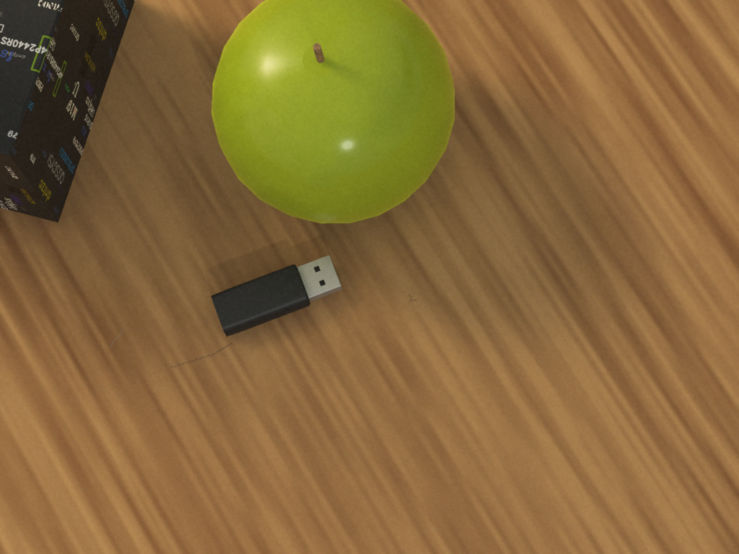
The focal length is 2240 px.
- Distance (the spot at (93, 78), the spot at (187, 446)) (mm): 133
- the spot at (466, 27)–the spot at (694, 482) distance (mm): 180
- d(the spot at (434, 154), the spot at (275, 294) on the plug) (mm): 75
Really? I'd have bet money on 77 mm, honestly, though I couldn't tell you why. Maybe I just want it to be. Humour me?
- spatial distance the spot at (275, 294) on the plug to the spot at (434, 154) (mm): 75
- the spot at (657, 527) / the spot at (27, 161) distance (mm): 238
